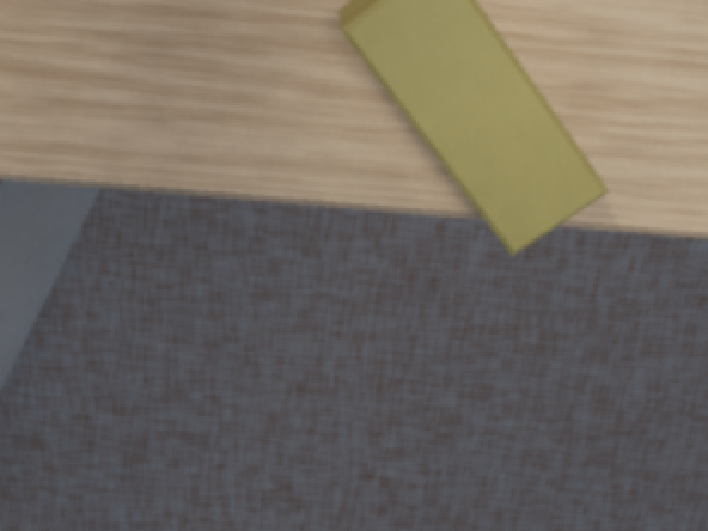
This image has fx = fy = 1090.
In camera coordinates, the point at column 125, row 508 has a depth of 139 centimetres.
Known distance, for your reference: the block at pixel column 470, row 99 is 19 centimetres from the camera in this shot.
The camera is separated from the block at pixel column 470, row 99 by 19 centimetres.
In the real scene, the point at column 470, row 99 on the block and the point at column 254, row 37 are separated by 4 centimetres, point to point.
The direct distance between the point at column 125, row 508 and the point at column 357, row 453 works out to 32 centimetres.
